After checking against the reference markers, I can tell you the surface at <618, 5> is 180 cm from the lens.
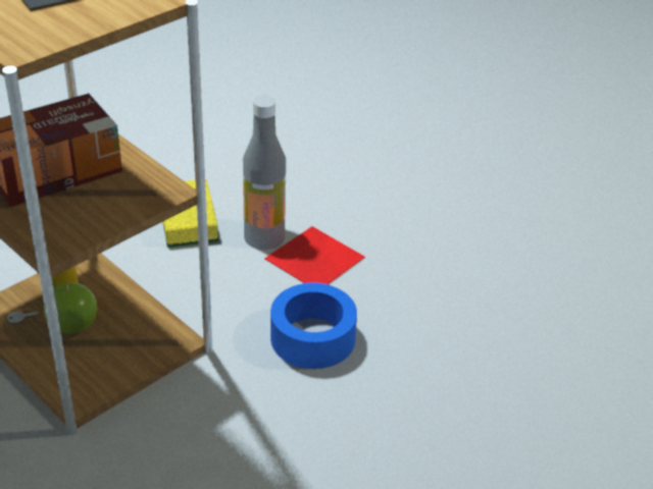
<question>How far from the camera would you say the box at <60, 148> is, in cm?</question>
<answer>98.1 cm</answer>
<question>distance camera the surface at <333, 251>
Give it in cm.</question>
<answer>127.7 cm</answer>
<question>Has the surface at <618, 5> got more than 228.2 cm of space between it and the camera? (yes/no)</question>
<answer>No</answer>
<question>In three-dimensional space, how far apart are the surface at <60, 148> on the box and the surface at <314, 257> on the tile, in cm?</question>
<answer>37.9 cm</answer>
